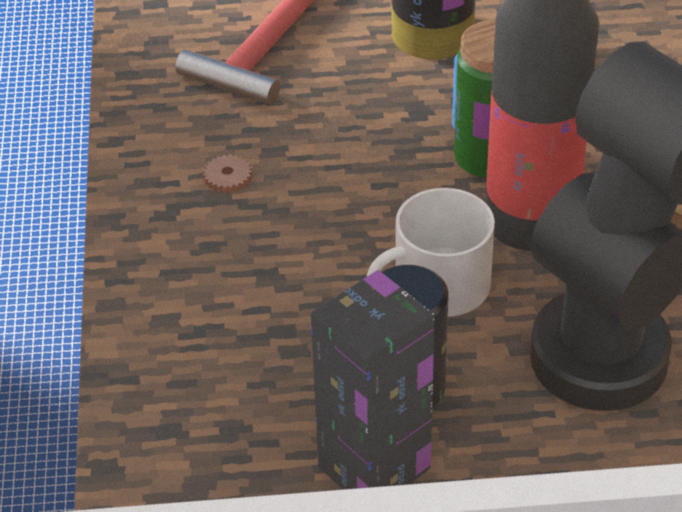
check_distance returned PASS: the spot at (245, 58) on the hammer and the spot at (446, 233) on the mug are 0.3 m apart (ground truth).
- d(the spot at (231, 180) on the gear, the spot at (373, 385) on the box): 0.4 m
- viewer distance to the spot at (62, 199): 2.5 m
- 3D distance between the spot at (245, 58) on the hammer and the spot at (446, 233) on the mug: 0.3 m
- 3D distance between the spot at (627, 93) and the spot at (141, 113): 0.6 m
